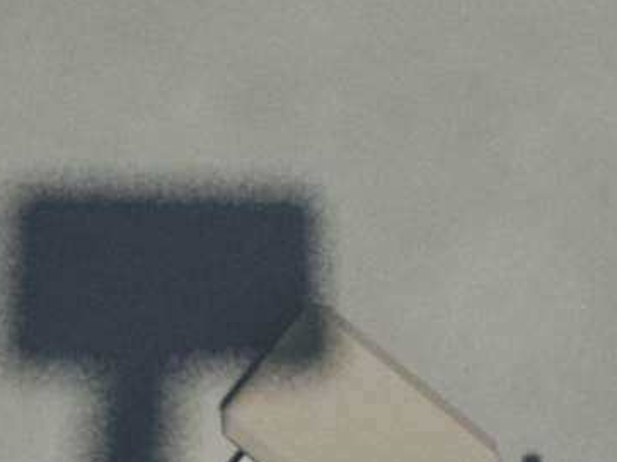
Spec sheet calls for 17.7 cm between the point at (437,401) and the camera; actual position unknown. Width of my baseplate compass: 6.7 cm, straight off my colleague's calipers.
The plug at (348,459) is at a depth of 12.3 cm.
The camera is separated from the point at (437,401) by 12.9 cm.
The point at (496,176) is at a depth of 15.8 cm.
